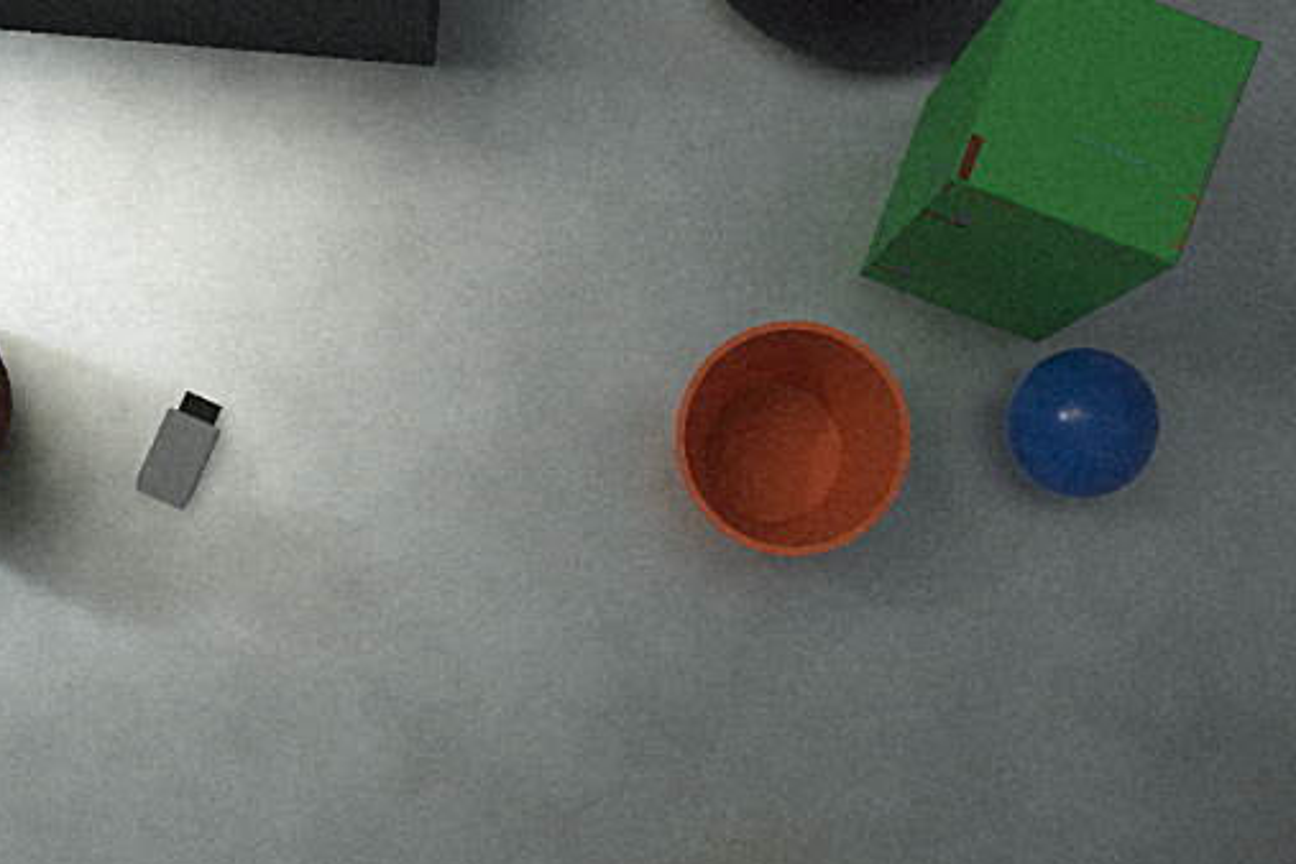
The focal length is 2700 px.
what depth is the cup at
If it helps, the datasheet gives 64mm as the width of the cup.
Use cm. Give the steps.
Real size ≈ 6.4 cm (as stated)
Edges: (676, 437), (908, 437)
Apparent size = 908 - 676 = 232 px
Depth = focal length · real size / apparent size = 2700 · 6.4 / 232 = 74.5 cm
